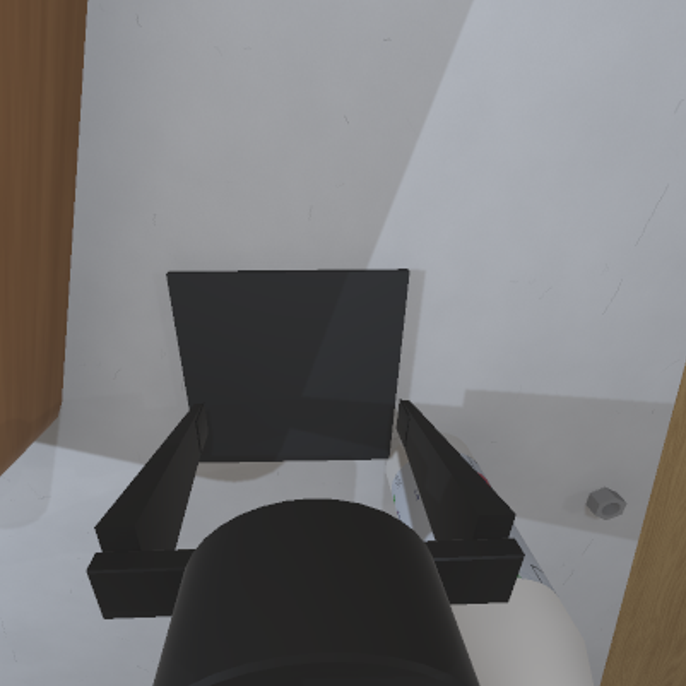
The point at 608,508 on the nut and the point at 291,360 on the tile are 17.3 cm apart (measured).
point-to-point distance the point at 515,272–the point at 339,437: 9.3 cm
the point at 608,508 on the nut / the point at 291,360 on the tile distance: 17.3 cm
